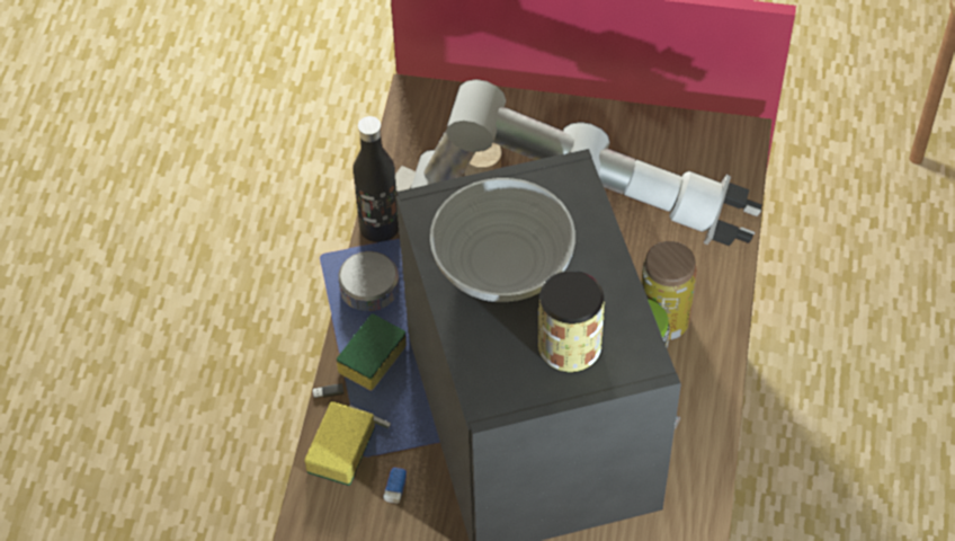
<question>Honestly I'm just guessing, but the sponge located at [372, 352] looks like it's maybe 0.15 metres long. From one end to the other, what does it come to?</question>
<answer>The span of the sponge located at [372, 352] along its longest direction is 0.1 metres.</answer>
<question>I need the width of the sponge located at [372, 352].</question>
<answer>The sponge located at [372, 352] measures 0.06 metres across.</answer>
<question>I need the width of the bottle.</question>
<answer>The bottle measures 0.06 metres across.</answer>
